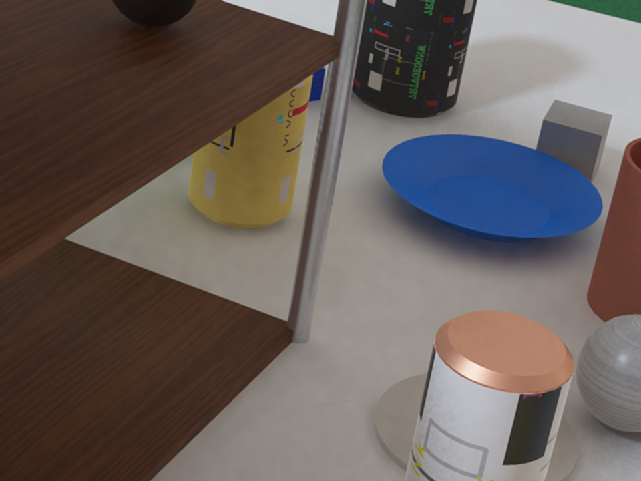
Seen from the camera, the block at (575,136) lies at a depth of 1025 millimetres.
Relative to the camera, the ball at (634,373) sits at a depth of 754 millimetres.
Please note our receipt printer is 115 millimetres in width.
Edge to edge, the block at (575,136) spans 43 millimetres.
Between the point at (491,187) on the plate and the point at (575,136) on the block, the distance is 68 millimetres.
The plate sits 1006 millimetres from the camera.
